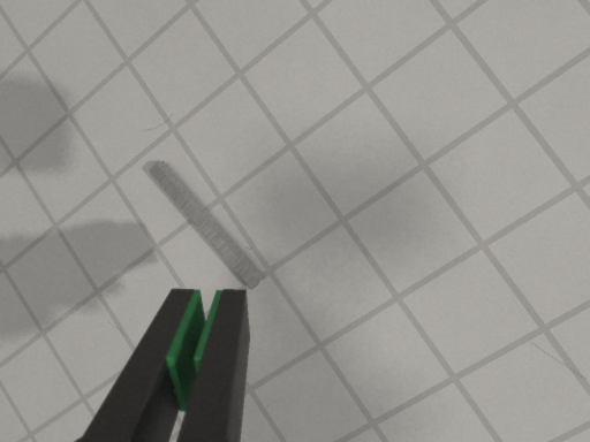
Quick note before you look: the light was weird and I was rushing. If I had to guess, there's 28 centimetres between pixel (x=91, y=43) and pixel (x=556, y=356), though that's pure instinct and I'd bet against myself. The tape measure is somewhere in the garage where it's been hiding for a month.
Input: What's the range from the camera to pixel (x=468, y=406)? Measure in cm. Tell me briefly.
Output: 13.4 centimetres, roughly.
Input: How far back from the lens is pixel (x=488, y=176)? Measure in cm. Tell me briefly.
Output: It's 13 centimetres away.
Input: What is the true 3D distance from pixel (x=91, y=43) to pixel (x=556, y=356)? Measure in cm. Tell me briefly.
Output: roughly 24.9 centimetres
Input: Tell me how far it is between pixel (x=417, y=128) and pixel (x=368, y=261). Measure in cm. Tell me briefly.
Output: Around 6 centimetres, point to point.
